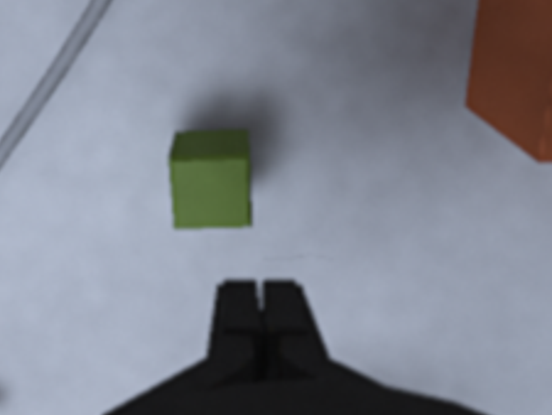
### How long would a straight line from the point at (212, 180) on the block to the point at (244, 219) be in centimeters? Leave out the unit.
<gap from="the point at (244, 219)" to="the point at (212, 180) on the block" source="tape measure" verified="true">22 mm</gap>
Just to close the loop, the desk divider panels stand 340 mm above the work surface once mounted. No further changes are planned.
2.2

